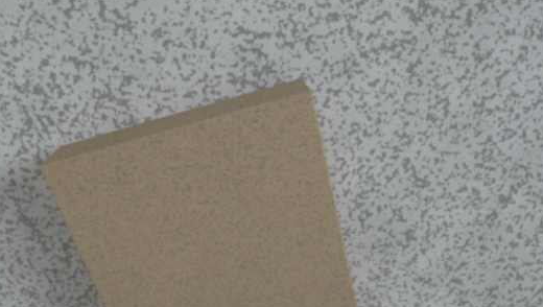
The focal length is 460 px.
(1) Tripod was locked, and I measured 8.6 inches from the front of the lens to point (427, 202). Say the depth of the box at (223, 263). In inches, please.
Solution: 7.4 inches from the camera.
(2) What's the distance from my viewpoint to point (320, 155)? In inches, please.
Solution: 6.9 inches.
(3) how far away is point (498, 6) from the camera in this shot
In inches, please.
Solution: 7.6 inches.
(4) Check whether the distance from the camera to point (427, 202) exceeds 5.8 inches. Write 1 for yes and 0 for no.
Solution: 1
